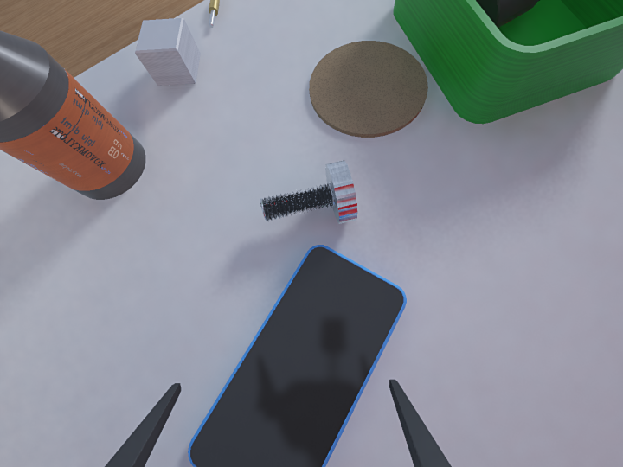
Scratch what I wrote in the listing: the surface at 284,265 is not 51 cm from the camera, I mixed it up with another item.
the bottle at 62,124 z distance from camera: 16.2 cm
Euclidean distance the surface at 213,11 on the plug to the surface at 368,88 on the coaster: 16.2 cm
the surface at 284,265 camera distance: 19.6 cm
